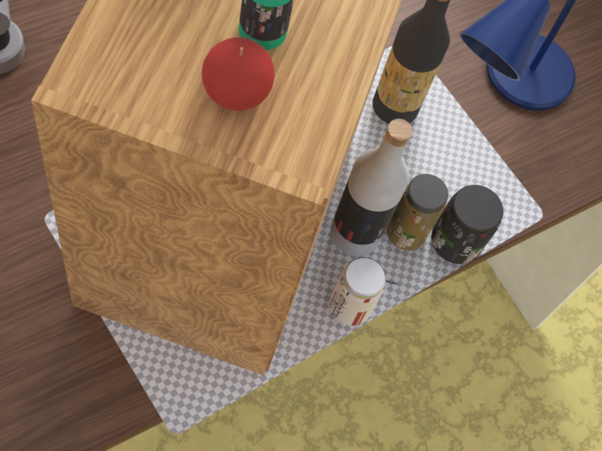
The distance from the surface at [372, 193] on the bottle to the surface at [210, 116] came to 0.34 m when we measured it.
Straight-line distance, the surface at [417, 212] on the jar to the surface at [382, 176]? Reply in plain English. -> From the surface at [417, 212] on the jar to the surface at [382, 176] it is 0.098 m.
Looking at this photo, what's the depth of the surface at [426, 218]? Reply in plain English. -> The surface at [426, 218] has a depth from the camera of 1.127 m.
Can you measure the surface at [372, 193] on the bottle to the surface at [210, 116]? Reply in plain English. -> Taking depth into account, the surface at [372, 193] on the bottle and the surface at [210, 116] are 0.34 m apart.
